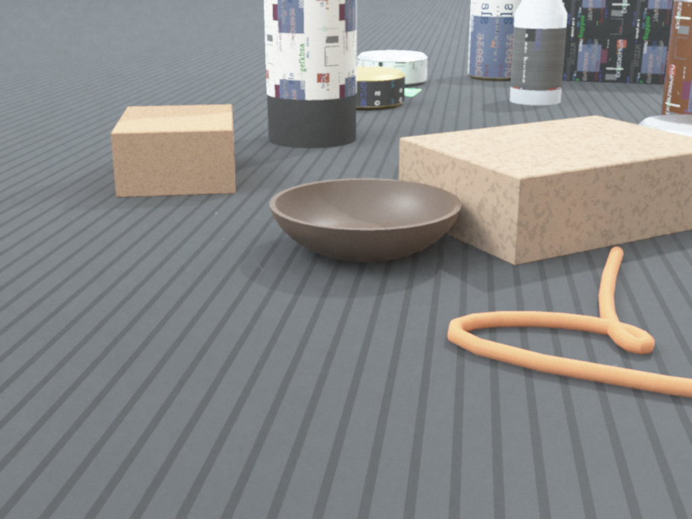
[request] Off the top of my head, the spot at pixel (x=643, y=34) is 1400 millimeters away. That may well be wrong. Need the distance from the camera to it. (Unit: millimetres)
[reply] 1068 millimeters.
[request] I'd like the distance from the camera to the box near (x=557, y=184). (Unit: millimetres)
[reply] 462 millimeters.
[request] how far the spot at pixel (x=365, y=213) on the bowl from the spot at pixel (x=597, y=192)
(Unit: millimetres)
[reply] 132 millimeters.
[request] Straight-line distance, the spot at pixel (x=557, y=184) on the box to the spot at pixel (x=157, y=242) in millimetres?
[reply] 221 millimeters.
